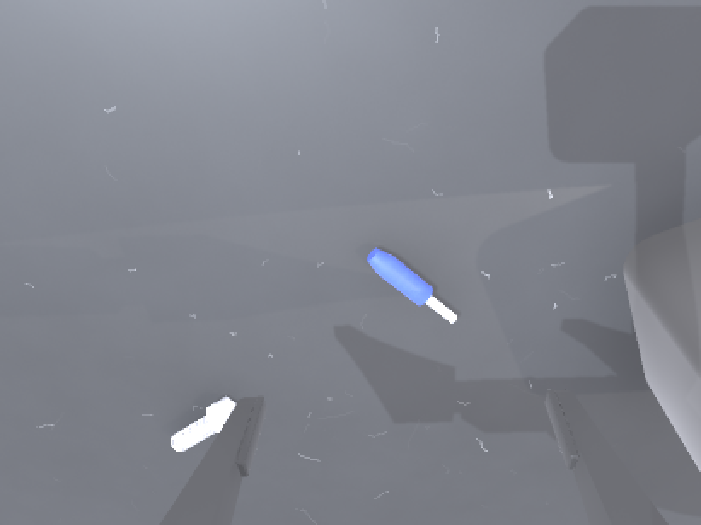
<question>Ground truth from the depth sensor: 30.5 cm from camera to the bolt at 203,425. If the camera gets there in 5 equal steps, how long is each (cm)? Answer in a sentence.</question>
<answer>It works out to 6.1 cm.</answer>
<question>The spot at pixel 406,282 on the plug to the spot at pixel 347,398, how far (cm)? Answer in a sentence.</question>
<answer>I get 10.4 cm.</answer>
